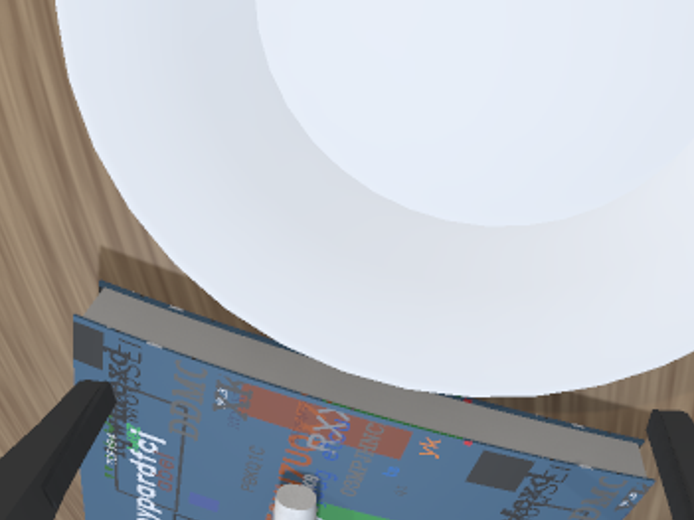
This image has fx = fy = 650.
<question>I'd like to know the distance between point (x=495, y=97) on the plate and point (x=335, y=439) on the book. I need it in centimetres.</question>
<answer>10.7 cm</answer>
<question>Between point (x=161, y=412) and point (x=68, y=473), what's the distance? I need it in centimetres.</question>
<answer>11.3 cm</answer>
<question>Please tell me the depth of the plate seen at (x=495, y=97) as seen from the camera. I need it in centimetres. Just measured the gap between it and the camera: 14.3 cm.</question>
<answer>14.3 cm</answer>
